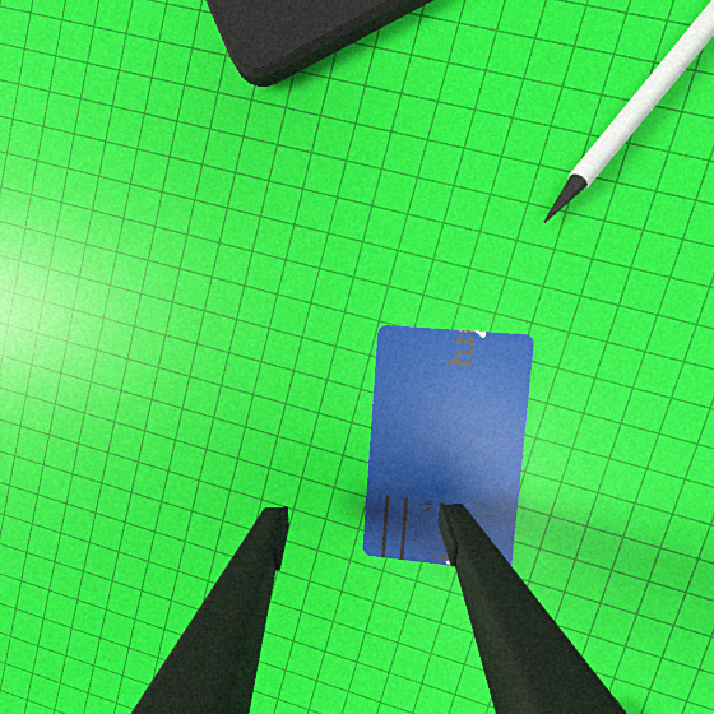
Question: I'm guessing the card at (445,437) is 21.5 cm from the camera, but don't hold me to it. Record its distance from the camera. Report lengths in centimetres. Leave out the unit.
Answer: 13.5

